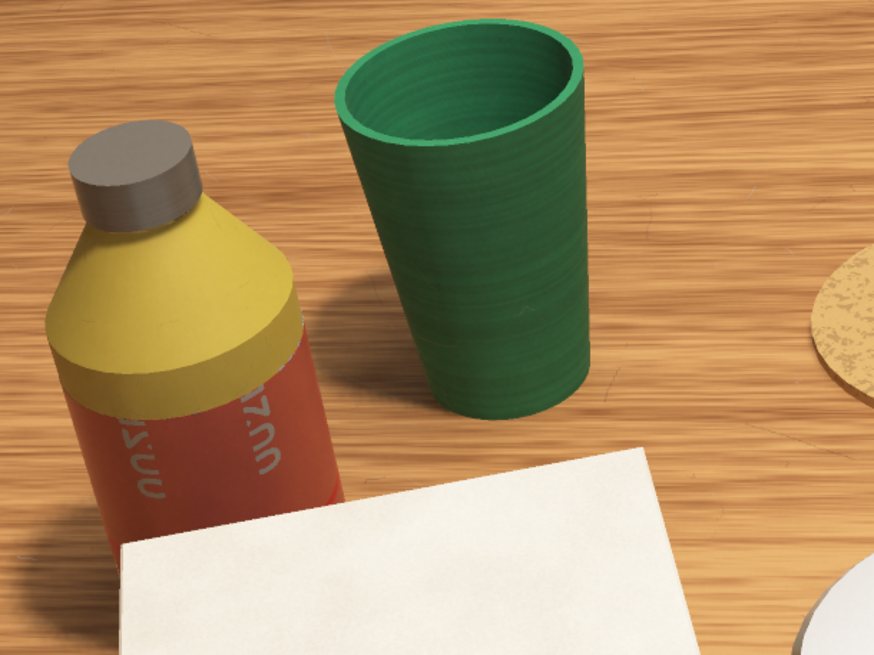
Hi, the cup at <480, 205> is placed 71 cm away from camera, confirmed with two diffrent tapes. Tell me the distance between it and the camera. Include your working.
Depth = 71.0 cm (from the question)
So the depth is 71.0 cm.
